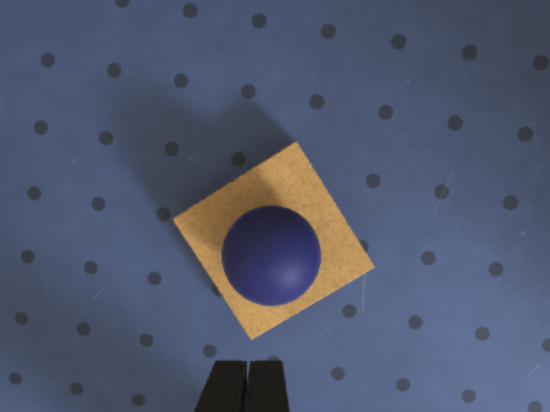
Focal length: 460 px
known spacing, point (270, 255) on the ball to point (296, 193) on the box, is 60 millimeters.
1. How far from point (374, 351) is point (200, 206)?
154 millimeters.
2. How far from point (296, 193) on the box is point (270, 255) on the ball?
60 millimeters.
